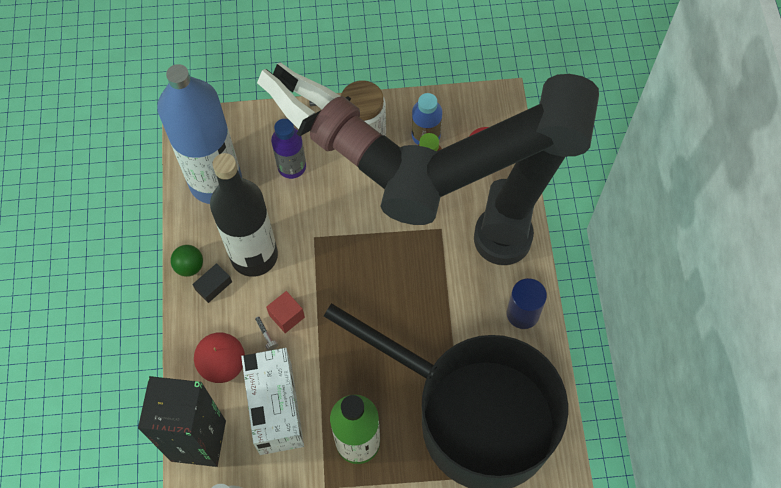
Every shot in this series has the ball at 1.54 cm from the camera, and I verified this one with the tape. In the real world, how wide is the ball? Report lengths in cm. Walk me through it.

1.54 cm can't be right, so I'll go by the picture.
Depth ≈ 154.5 cm
Endpoints: (170, 260), (202, 260)
Apparent size = 202 - 170 = 32 px
Focal length ≈ 1010 px
Actual size = depth * apparent size / focal length = 154.5 * 32 / 1010 = 4.9 cm
